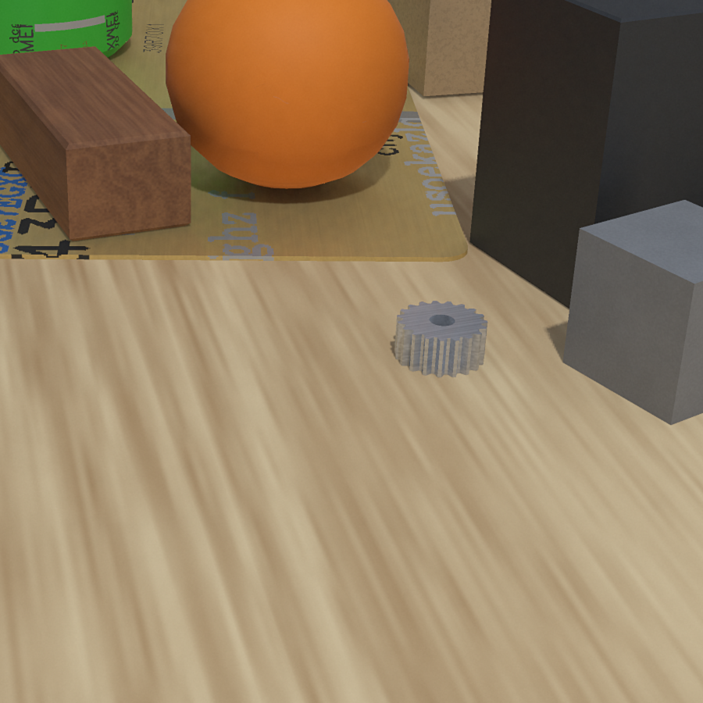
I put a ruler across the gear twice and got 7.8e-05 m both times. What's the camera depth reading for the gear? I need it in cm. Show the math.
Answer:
7.8e-05 m can't be right, so I'll go by the picture.
Real size ≈ 2.4 cm
Edges: (395, 336), (485, 342)
Size in pixels = √((485 − 395)² + (342 − 336)²) = 90 px
Focal length ≈ 1500 px
Distance = focal length × real size / size in pixels = 1500 × 2.4 / 90 = 40.0 cm
